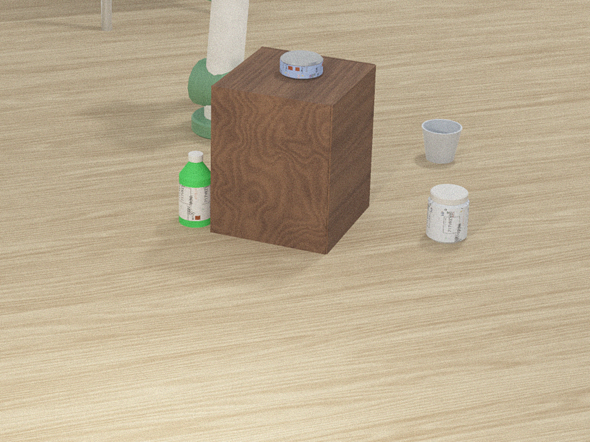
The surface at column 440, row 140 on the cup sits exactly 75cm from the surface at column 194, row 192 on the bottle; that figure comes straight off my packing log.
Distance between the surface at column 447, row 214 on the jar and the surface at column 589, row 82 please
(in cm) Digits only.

126

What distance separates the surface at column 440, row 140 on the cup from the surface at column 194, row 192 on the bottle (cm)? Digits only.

75

